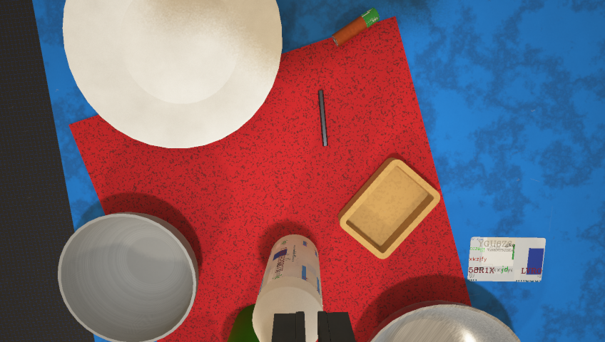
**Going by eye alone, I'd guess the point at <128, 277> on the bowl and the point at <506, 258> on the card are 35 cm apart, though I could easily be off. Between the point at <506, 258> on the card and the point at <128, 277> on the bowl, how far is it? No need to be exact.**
Roughly 44 cm.

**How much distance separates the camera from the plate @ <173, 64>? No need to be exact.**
Roughly 35 cm.

